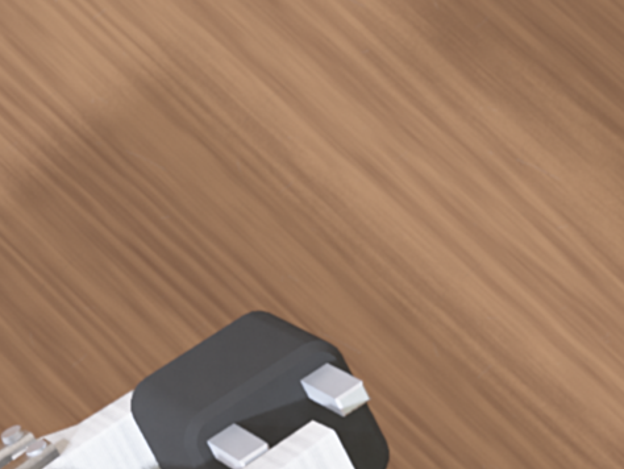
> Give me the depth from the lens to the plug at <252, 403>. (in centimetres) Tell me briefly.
I'd estimate 59.3 cm.
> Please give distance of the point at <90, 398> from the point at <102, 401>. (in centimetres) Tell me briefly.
That's roughly 0.7 cm.
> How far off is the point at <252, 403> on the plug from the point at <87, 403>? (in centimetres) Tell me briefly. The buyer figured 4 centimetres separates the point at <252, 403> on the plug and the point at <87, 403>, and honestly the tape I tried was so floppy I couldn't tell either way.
Roughly 105.4 cm in a straight line.
